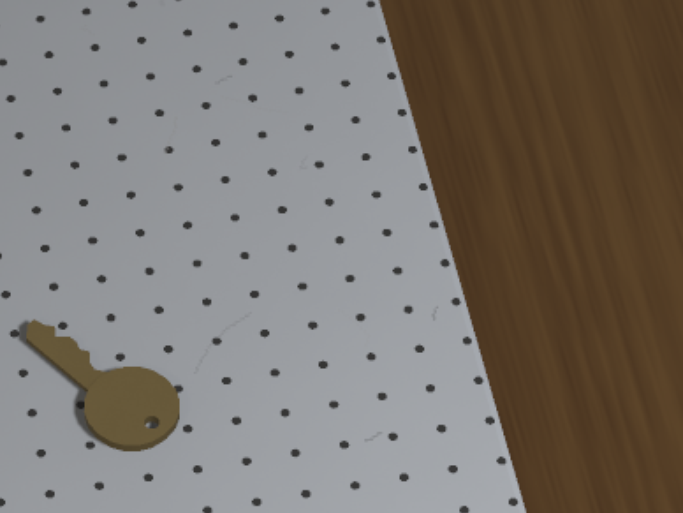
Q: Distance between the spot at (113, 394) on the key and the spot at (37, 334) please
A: 0.03m
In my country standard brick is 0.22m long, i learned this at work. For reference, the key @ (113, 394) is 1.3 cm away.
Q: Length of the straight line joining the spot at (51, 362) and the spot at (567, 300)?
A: 1.04m
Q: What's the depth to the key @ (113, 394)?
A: 1.3 cm can't be right. It looks like about 1.28m.
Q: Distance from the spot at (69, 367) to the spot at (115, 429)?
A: 0.02m
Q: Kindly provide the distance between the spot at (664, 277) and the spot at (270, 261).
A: 1.02m
